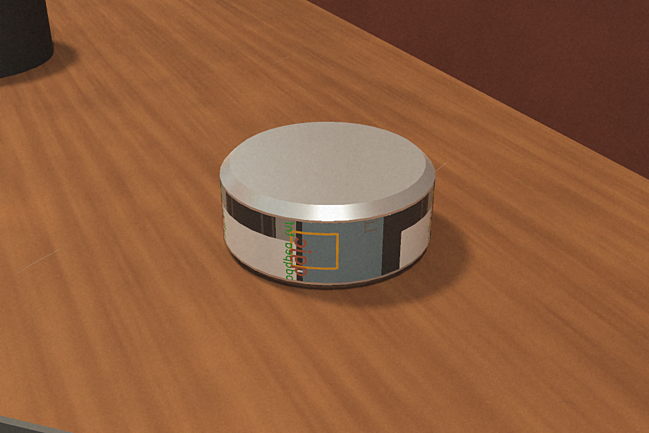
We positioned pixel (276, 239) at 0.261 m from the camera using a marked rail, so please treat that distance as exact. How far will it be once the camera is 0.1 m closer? 0.161 m
